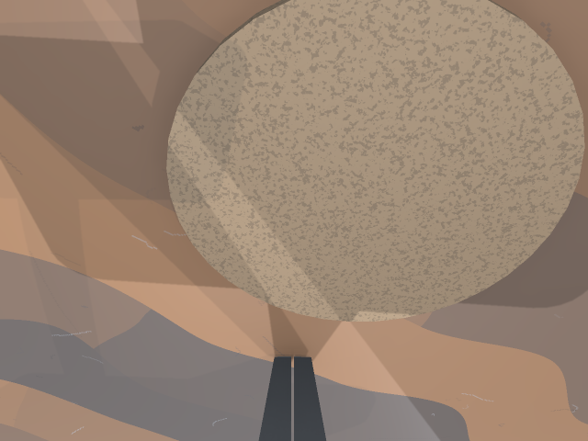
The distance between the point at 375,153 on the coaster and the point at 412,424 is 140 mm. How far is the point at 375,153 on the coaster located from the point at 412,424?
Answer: 140 mm
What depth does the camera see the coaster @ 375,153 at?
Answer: 92 mm
